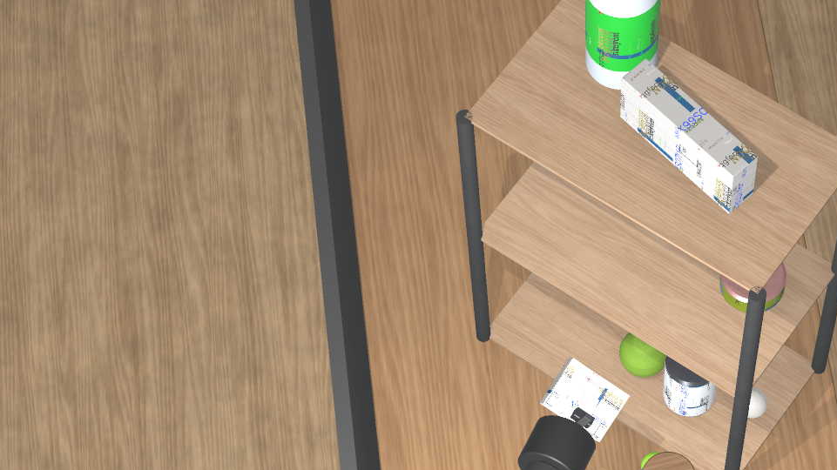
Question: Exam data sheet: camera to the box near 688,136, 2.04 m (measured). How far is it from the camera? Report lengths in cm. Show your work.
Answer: Distance from the camera ≈ 204.0 cm (given)
There's nothing to calculate: the depth is 204.0 cm.
